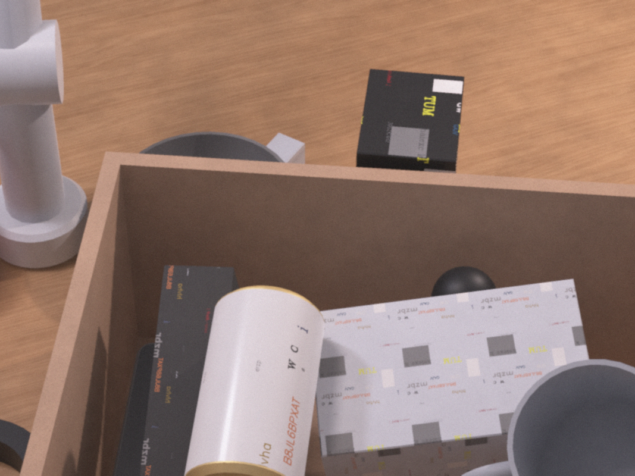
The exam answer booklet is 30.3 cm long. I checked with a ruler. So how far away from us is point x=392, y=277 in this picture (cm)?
112.4
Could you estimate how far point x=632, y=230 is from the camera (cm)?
107.4
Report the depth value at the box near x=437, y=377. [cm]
97.8
